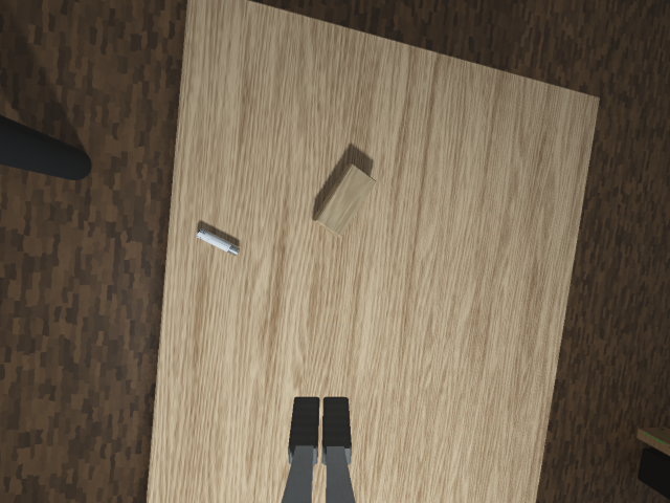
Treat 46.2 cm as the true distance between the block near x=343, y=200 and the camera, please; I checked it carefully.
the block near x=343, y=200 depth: 46.2 cm.
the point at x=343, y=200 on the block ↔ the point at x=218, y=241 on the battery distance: 16.7 cm.
